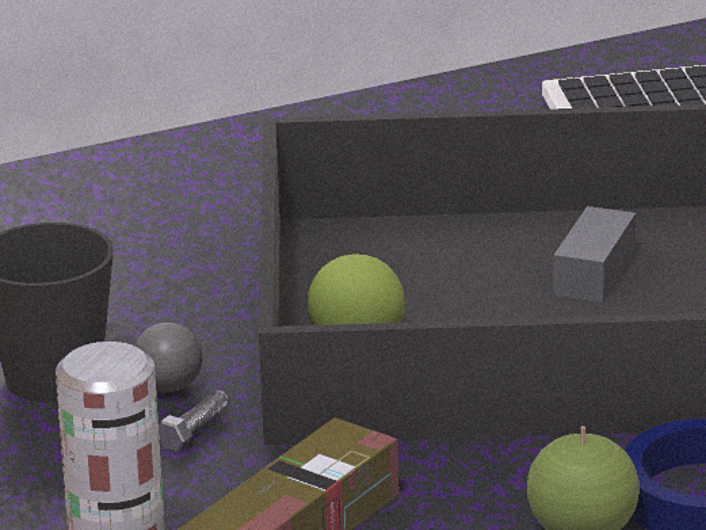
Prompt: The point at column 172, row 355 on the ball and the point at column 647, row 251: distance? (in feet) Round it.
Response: 1

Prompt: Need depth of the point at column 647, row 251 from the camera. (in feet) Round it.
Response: 7

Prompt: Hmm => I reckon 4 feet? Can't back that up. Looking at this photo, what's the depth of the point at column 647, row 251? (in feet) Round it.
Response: 7

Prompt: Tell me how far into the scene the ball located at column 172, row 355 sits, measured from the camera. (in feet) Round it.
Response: 6

